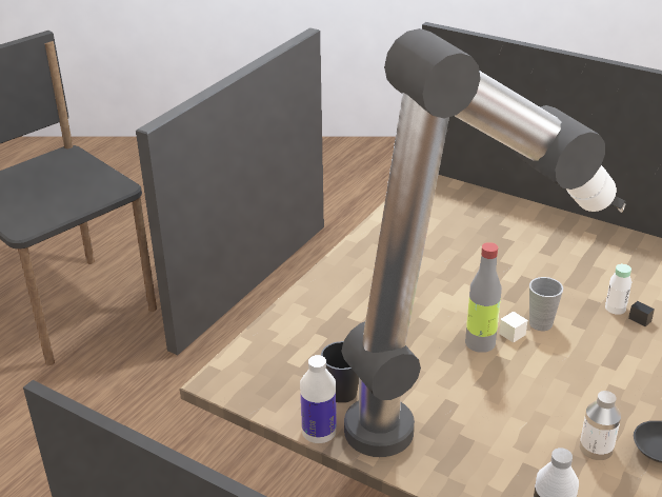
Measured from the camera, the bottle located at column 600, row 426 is 158 cm away.
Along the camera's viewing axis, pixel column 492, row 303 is 179 cm out.
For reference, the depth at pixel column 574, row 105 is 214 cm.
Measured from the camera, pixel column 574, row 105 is 214 cm away.
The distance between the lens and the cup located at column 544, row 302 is 186 cm.
